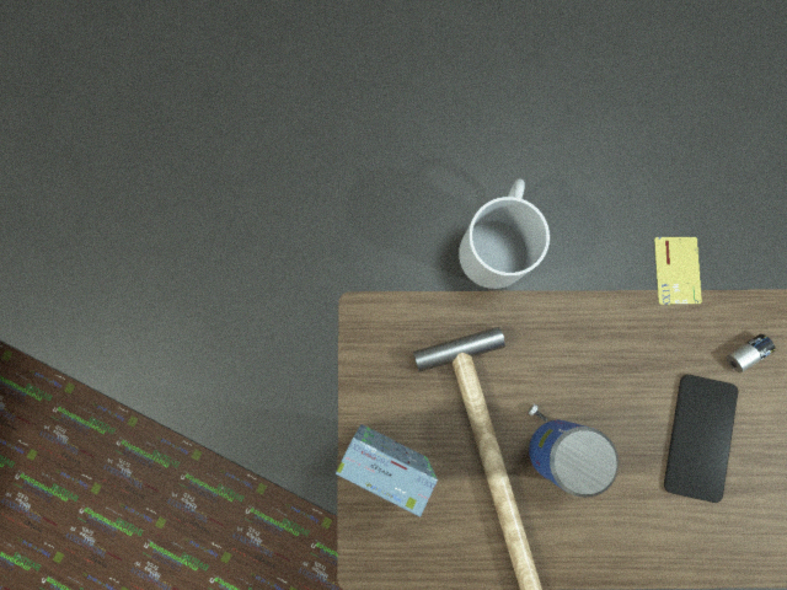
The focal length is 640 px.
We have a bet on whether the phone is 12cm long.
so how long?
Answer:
About 14.5cm.
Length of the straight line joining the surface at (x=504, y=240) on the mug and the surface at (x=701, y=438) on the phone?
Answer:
About 34.1cm.
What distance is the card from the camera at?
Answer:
About 81.4cm.
